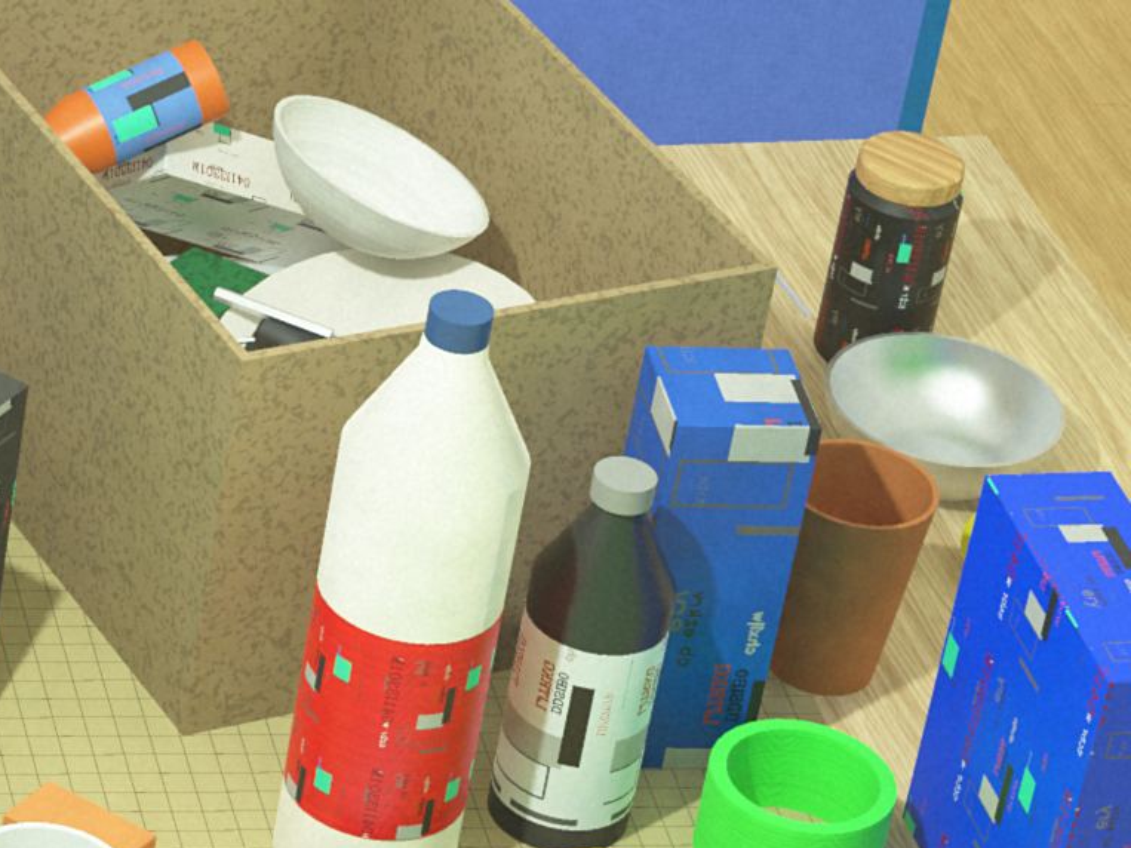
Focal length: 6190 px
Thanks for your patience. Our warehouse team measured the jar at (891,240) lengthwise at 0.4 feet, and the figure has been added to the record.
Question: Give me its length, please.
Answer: 0.4 feet

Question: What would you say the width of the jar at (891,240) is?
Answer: 0.2 feet

